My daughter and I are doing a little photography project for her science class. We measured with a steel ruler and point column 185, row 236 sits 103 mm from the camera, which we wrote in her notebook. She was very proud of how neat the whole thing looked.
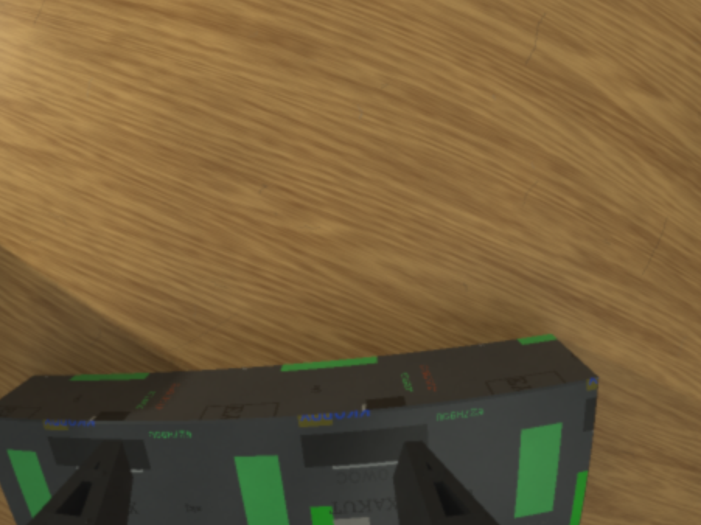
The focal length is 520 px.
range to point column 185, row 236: 103 mm
